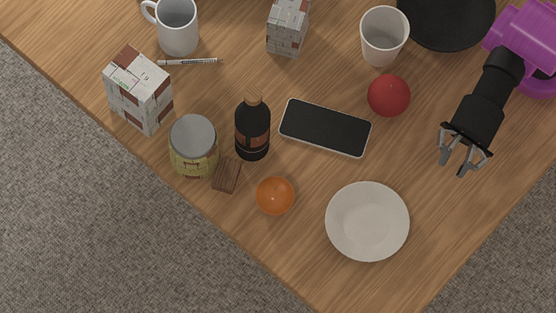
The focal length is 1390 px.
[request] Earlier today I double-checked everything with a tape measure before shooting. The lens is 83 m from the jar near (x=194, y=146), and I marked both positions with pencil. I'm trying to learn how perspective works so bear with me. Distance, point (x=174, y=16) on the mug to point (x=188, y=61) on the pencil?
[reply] ~0.09 m
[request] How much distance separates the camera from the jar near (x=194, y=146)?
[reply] About 2.31 m, going by the photo. Is 83 m a typo?
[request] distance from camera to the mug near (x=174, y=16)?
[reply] ~2.48 m
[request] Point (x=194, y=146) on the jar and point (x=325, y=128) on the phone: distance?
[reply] ~0.26 m
